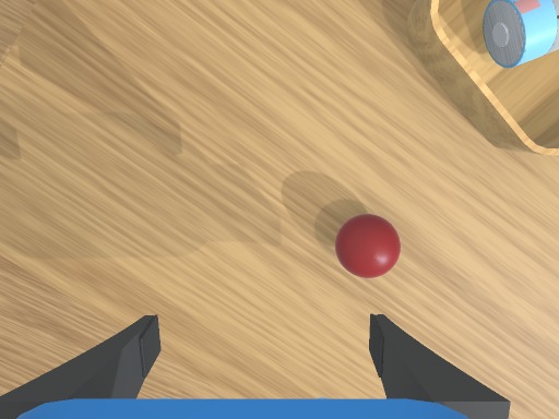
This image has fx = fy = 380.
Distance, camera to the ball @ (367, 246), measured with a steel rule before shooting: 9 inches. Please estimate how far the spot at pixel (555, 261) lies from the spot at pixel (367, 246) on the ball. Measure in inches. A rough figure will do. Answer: 6
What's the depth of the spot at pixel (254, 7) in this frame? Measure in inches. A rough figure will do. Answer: 9
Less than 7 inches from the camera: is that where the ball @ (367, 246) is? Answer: no
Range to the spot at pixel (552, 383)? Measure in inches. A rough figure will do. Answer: 12
